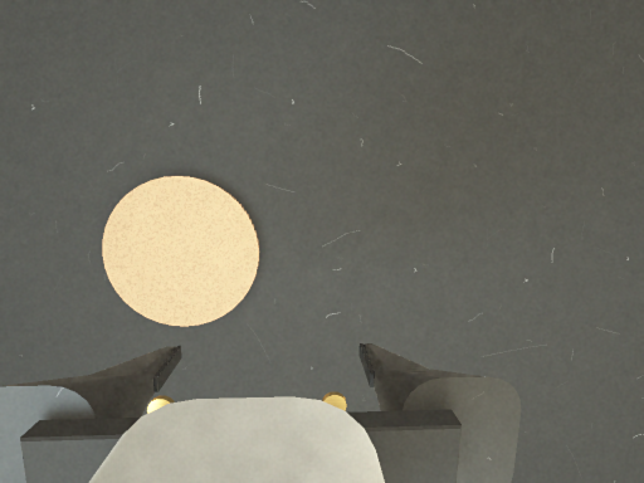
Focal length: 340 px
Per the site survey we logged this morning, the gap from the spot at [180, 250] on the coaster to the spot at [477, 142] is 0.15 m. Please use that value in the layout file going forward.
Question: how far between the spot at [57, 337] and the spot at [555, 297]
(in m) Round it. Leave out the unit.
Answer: 0.25

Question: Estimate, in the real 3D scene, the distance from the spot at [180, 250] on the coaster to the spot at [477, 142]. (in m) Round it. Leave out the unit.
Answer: 0.15

